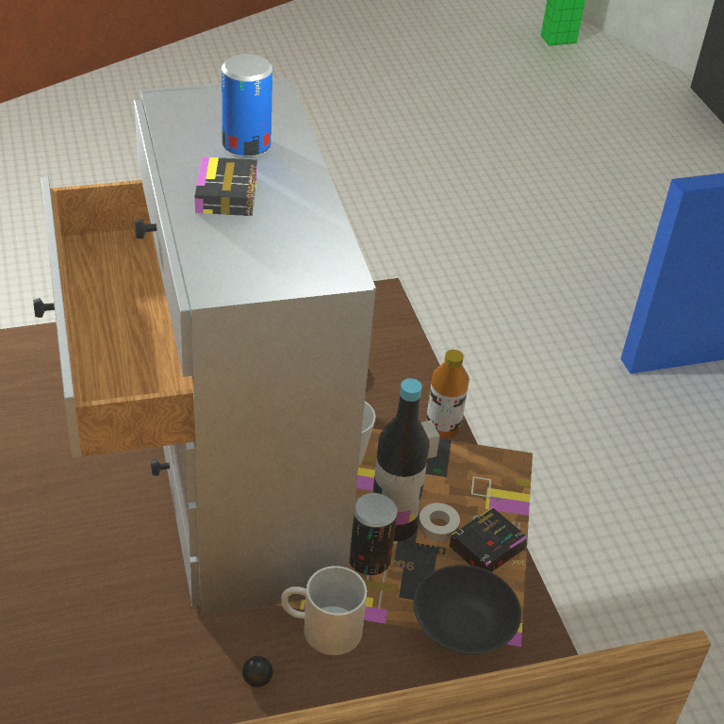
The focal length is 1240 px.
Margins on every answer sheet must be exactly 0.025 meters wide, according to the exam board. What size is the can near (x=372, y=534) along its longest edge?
Approximately 0.13 meters.

